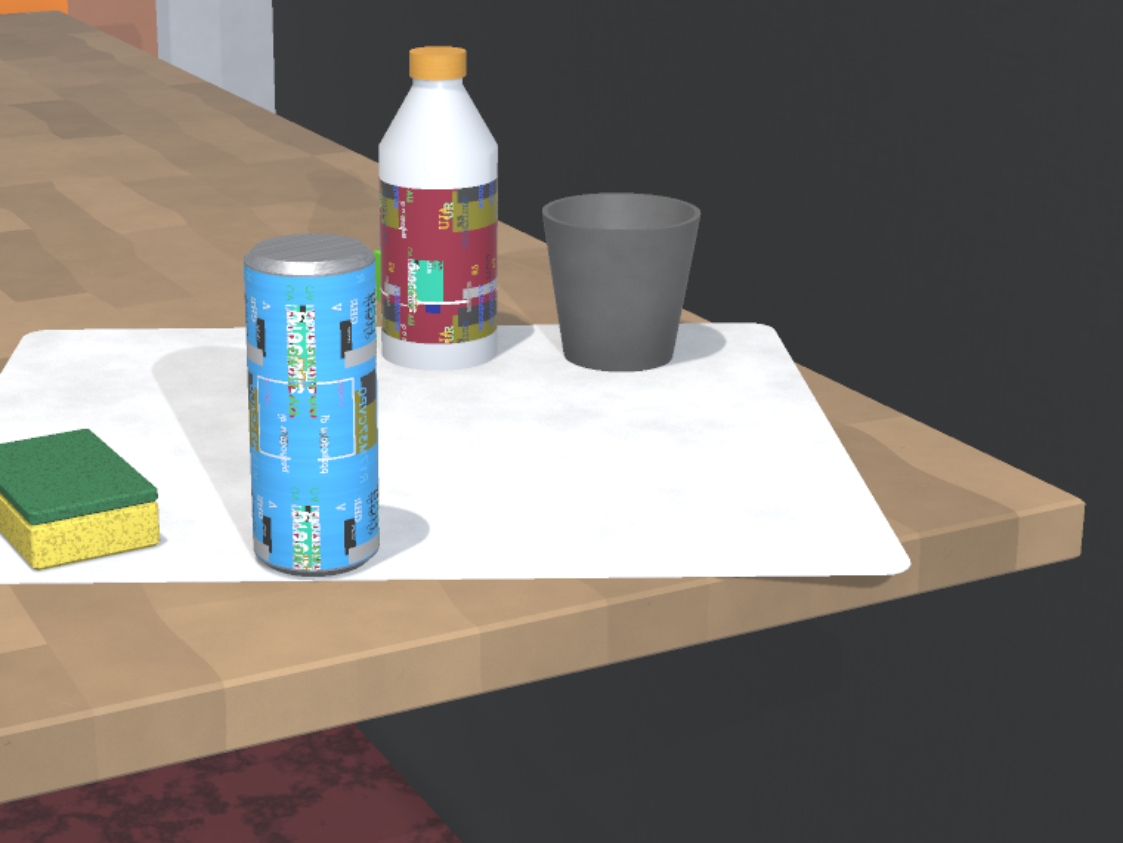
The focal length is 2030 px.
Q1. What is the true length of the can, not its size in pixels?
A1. 13.9 centimetres

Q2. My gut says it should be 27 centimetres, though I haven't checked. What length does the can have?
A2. 13.9 centimetres

